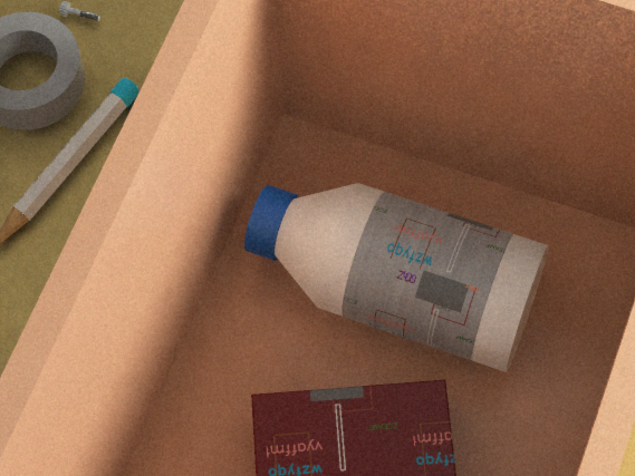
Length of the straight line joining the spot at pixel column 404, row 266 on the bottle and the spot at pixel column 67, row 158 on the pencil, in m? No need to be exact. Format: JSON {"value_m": 0.17}
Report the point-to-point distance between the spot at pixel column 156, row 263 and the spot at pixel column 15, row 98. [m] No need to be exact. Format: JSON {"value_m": 0.16}
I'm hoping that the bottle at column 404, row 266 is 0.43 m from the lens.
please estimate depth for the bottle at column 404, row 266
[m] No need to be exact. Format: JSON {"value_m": 0.74}
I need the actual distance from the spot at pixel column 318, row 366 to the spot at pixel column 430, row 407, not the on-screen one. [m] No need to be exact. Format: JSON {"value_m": 0.06}
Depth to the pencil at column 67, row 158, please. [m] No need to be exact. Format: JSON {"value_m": 0.82}
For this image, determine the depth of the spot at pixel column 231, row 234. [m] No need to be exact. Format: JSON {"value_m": 0.81}
